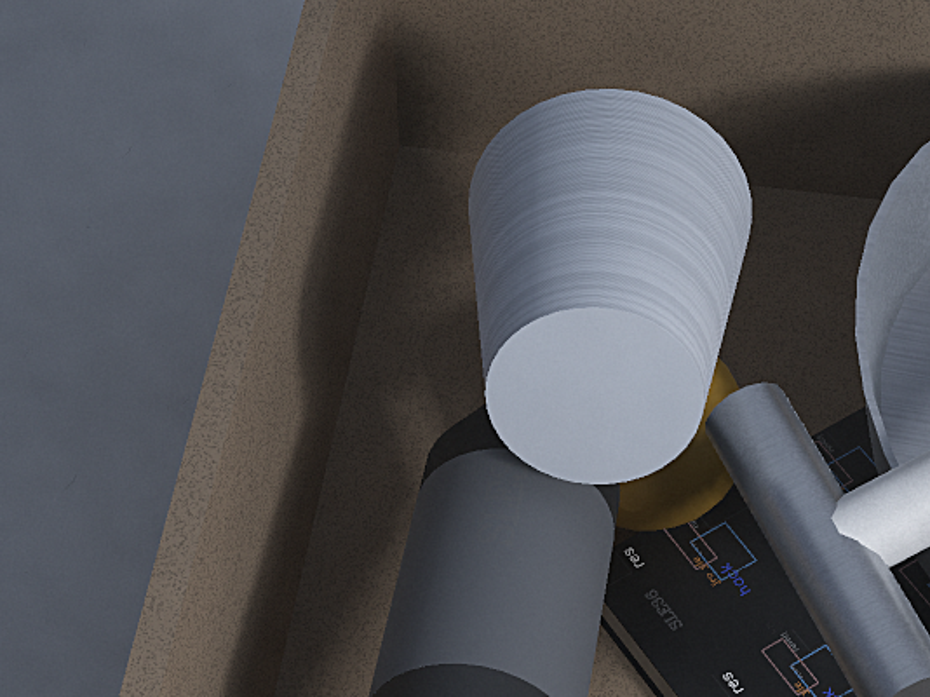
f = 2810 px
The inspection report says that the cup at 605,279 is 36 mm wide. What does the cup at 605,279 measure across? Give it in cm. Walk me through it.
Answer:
Physical size ≈ 3.6 cm, as given
No estimate is needed, so the answer is 3.6 cm.
